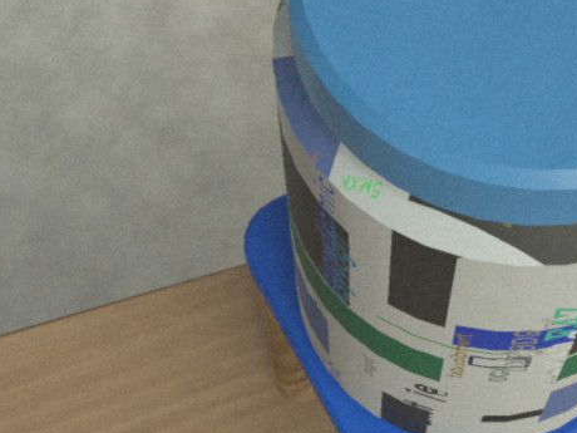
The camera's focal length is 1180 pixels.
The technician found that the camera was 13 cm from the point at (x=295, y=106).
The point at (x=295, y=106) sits 13 cm from the camera.
